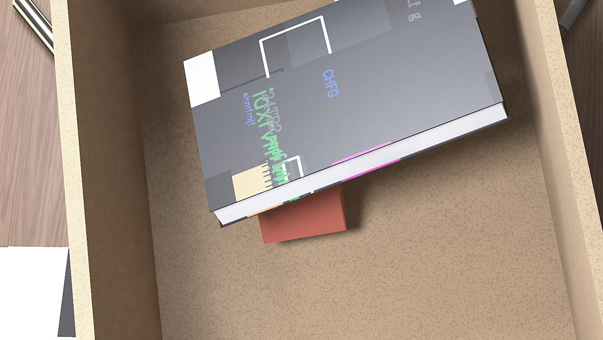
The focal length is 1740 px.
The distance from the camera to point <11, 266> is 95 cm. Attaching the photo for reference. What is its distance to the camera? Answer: 95 cm
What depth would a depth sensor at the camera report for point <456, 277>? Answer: 92 cm
